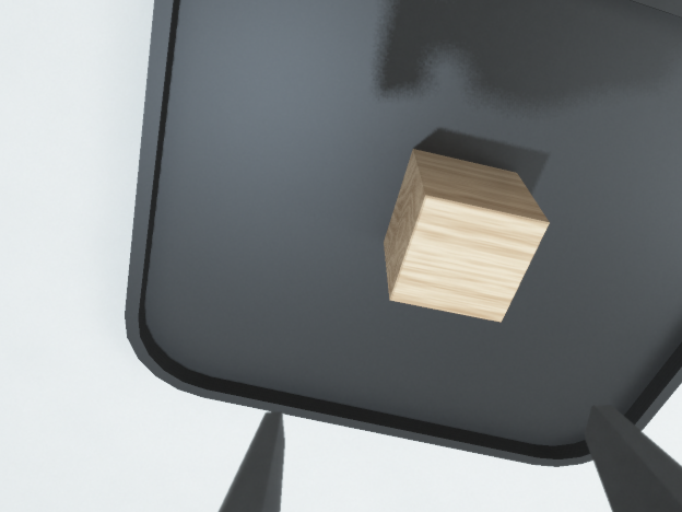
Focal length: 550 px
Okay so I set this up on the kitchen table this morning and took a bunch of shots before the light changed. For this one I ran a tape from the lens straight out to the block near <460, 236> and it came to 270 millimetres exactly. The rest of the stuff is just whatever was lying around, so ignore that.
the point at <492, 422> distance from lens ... 428 millimetres.
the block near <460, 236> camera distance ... 270 millimetres.
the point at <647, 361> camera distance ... 393 millimetres.
